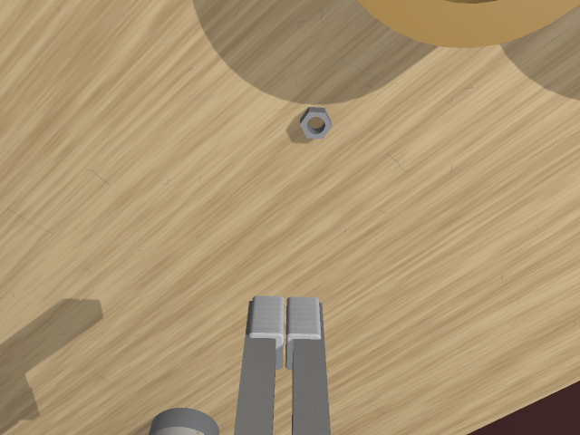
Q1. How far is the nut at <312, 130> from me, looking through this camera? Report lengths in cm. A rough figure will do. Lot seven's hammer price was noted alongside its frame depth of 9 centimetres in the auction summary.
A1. around 25 centimetres

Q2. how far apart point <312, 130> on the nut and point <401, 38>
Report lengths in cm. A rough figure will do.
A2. around 6 centimetres

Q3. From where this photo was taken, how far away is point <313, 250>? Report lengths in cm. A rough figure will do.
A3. around 29 centimetres

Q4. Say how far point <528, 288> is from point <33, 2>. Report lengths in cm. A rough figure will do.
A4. around 29 centimetres

